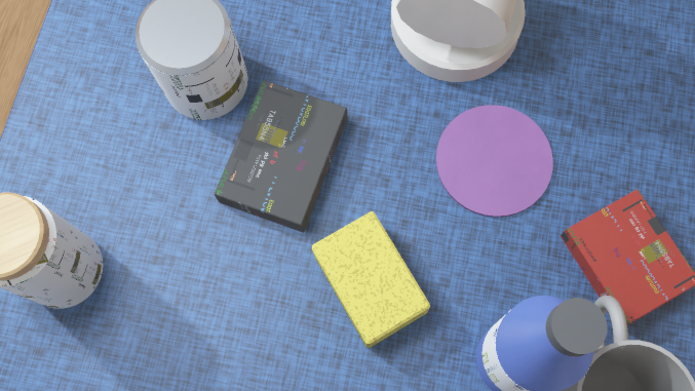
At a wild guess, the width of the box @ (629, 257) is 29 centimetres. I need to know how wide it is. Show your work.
Depth ≈ 69.3 cm
Edges: (591, 282), (668, 233)
Apparent size = √((668 - 591)² + (282 - 233)²) = 91 px
Focal length ≈ 870 px
Physical size = depth × apparent size / focal length = 69.3 × 91 / 870 = 7.2 cm
